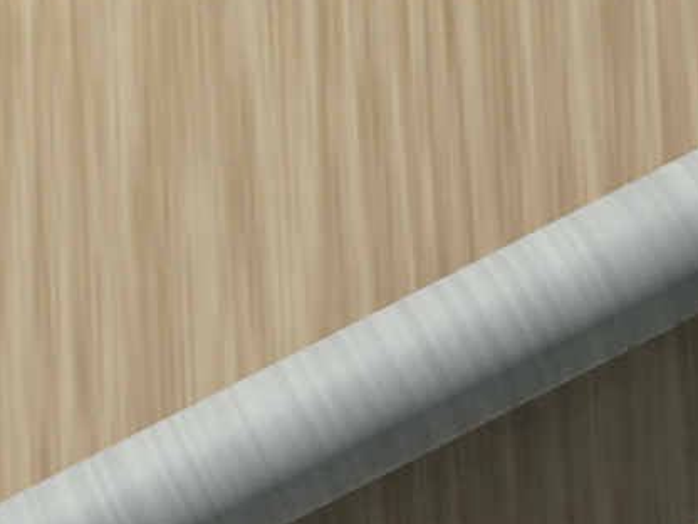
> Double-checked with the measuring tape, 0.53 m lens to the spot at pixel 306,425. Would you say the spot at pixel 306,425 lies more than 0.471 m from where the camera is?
Yes.
